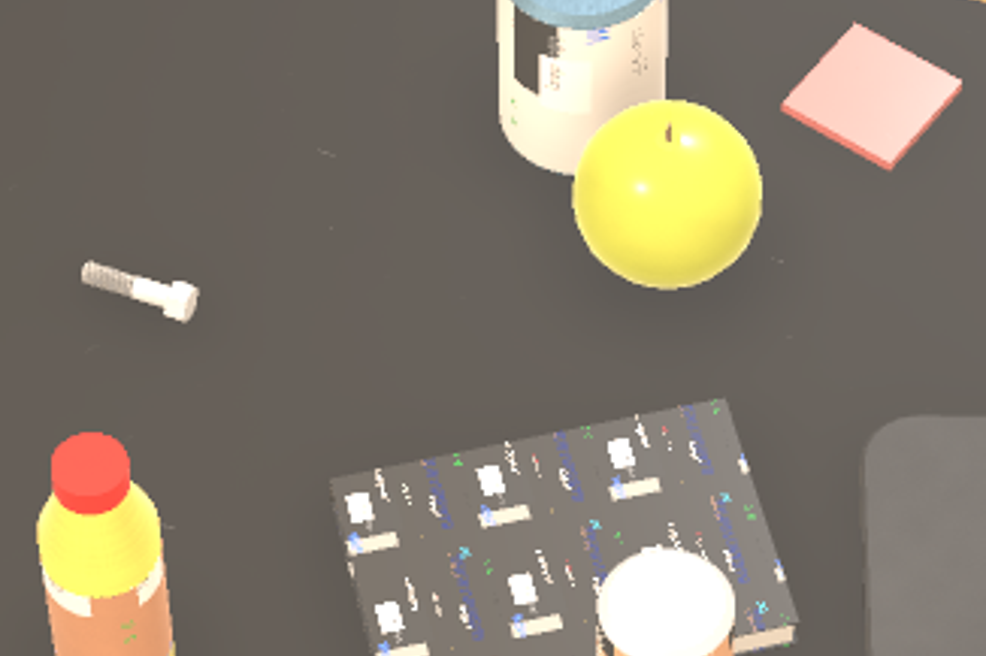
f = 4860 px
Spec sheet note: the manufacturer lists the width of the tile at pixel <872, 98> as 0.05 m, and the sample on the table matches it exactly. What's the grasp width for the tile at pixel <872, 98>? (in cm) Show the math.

Physical span = 5.0 cm (from the question)
There's nothing to calculate: the width is 5.0 cm.
